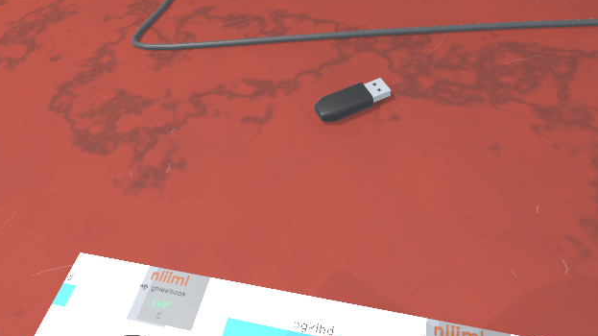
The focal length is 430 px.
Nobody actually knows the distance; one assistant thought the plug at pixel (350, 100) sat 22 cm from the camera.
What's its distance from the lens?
23.6 cm
